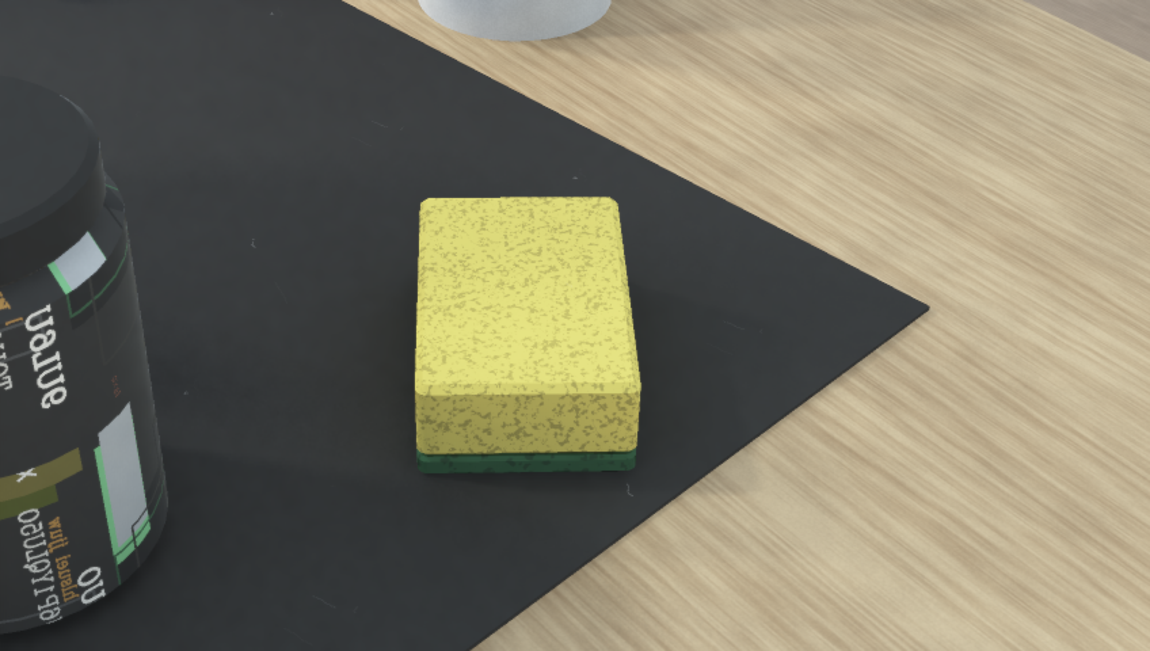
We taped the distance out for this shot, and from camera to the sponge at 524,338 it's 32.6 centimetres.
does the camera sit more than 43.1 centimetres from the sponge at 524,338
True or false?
false
